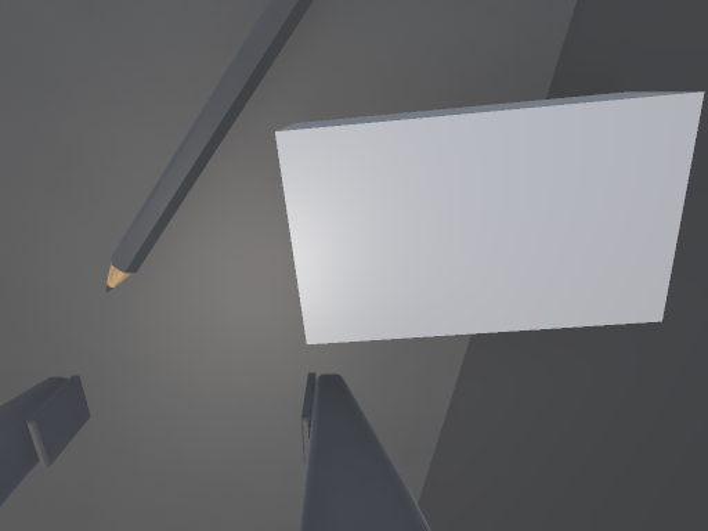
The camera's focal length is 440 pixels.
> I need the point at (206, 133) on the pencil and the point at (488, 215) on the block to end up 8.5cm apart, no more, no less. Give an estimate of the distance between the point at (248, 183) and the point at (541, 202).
7.6cm.
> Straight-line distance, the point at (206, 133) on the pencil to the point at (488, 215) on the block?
7.1cm.
